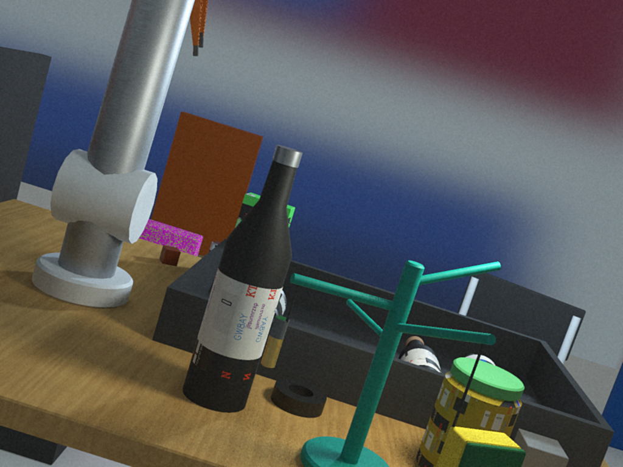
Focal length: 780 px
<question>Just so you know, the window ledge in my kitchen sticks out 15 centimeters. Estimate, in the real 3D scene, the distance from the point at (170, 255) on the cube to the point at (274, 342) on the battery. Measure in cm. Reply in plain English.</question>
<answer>I get 68.4 cm.</answer>
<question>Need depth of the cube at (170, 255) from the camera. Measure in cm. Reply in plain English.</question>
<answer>It's about 139.6 cm away.</answer>
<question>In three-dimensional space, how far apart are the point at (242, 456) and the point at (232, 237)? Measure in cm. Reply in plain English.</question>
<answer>It comes to 23.3 cm.</answer>
